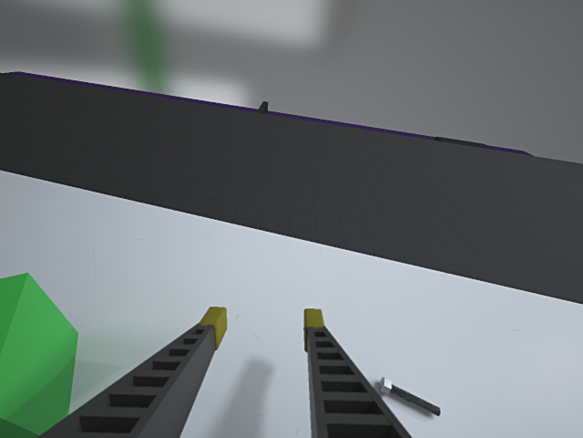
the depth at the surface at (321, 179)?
30 centimeters
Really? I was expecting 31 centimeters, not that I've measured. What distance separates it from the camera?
30 centimeters
